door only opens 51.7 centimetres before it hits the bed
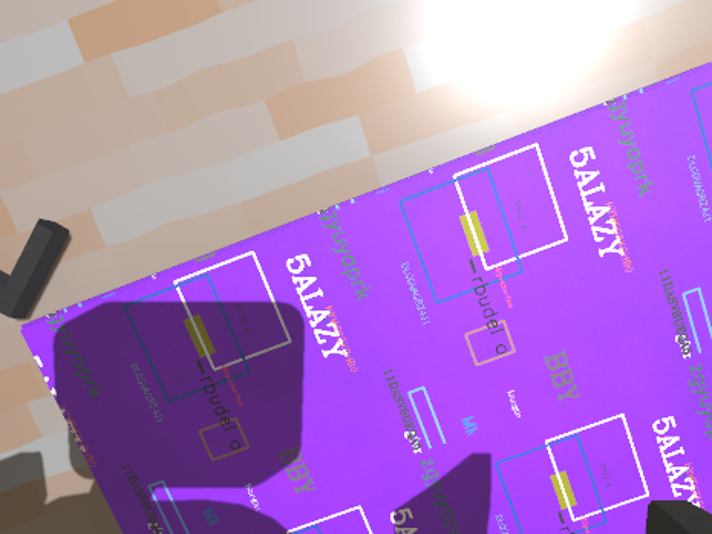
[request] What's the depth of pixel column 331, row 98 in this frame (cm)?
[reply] About 13.9 centimetres from the camera.
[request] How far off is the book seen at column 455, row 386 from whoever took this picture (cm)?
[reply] It's 13.6 centimetres away.
